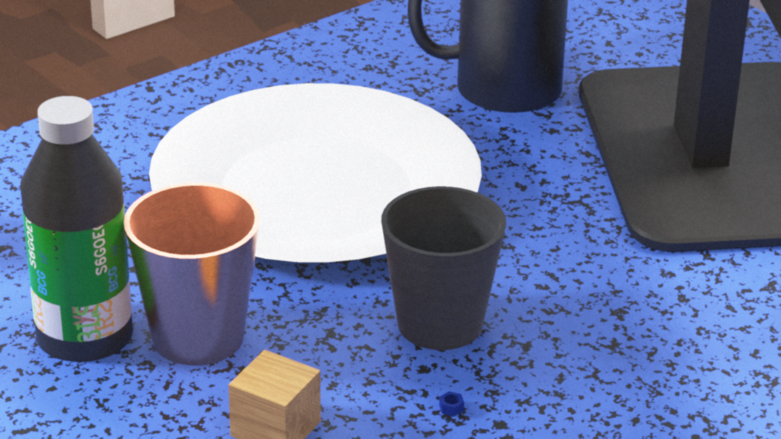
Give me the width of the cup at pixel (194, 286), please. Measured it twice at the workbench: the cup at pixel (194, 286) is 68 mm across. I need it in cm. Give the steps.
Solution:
Real size: about 6.8 cm (your figure)
So the width is 6.8 cm.
